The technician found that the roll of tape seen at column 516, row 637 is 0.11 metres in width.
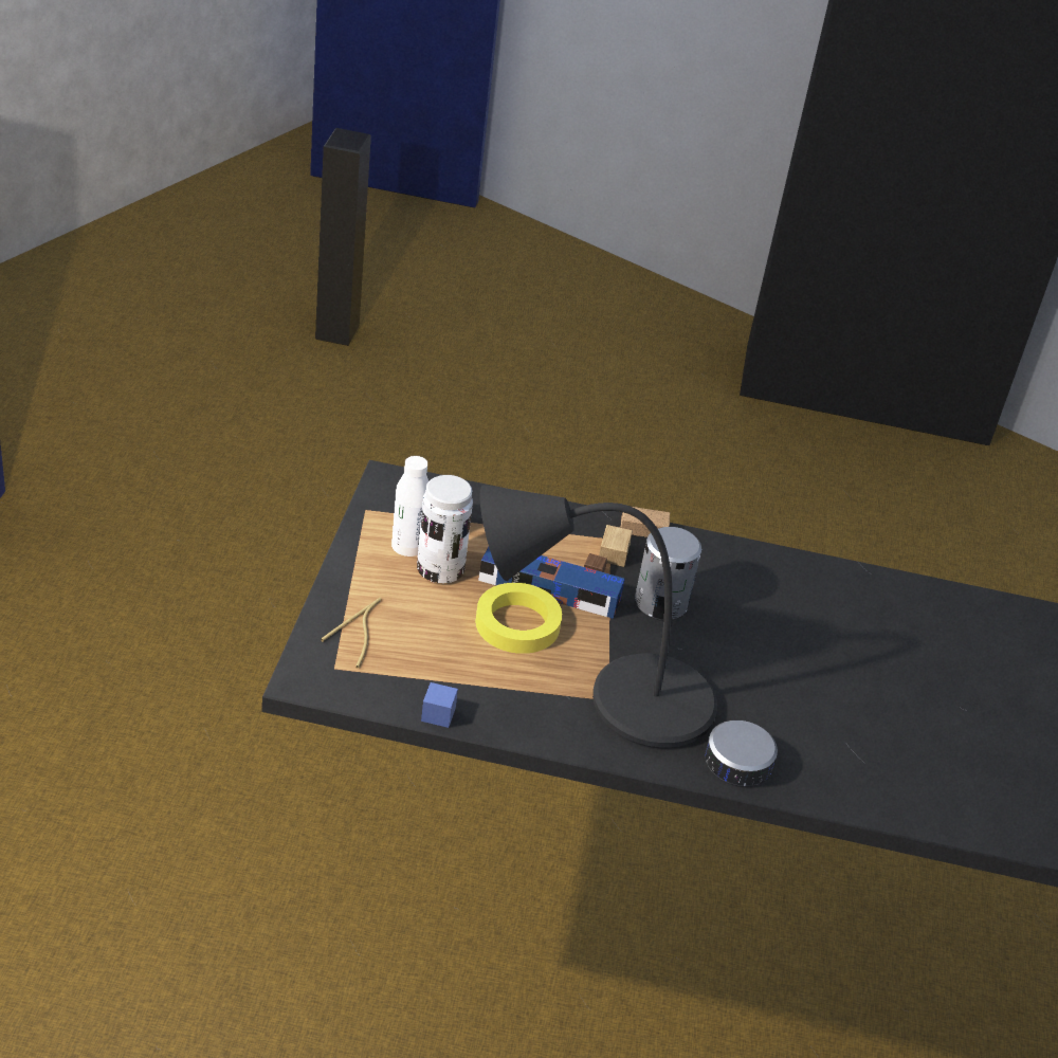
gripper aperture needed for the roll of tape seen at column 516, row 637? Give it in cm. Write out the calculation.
True size ~ 11.0 cm (given)
Answer: 11.0 cm
